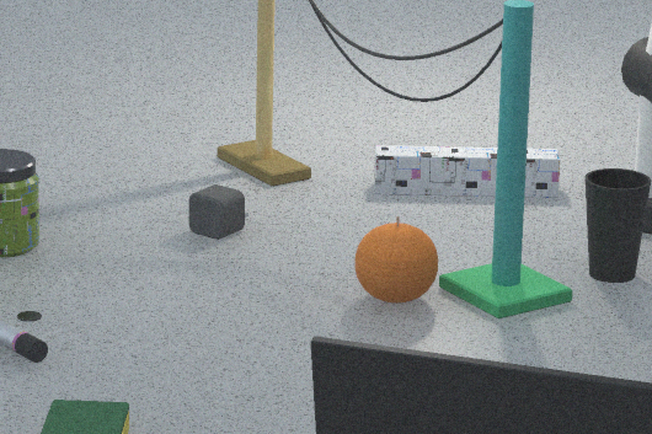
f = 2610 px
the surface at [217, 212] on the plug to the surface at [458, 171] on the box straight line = 0.3 m.
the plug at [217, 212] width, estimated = 0.06 m.
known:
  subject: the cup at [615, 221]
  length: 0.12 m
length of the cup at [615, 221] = 0.12 m.
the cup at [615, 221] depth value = 2.7 m.
